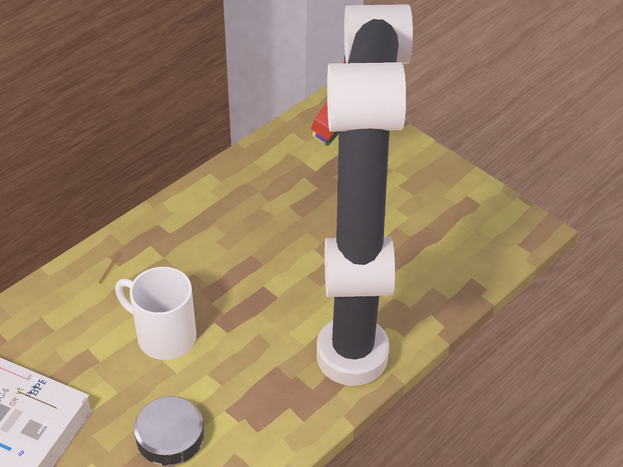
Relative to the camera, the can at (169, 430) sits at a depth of 129.7 cm.
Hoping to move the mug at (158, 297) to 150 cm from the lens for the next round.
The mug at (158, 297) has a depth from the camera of 143.1 cm.
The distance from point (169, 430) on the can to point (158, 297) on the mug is 20.8 cm.
